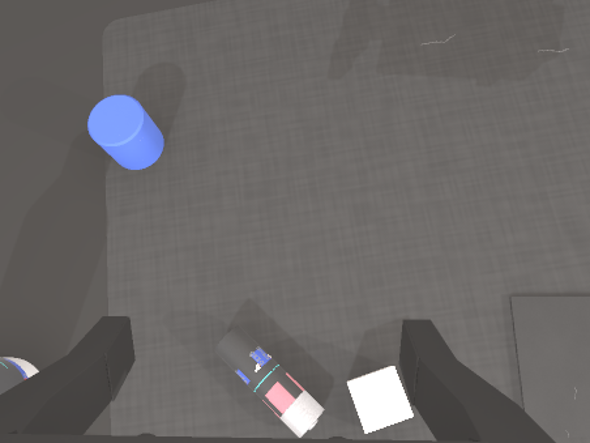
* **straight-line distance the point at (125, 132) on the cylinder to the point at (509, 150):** 25 cm.
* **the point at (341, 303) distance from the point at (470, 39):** 21 cm.
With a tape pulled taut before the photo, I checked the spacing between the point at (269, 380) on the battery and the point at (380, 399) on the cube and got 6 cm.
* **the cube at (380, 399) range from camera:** 25 cm.
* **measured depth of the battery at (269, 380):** 27 cm.
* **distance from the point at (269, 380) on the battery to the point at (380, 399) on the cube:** 6 cm.
